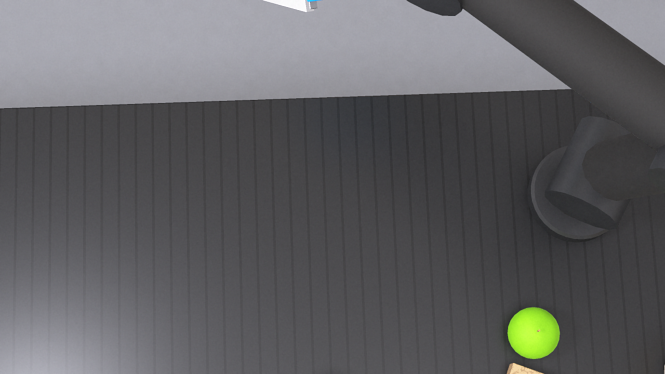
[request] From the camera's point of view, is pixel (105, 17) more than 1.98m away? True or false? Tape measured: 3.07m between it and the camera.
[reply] true
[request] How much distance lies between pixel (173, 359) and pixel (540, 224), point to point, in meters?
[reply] 0.62m
